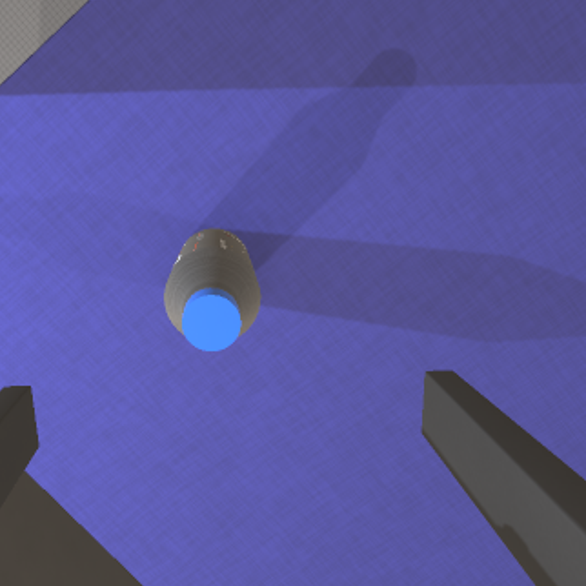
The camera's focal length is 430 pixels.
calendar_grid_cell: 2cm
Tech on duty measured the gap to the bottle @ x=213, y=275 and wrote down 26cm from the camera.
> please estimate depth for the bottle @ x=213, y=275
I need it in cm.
26 centimeters.
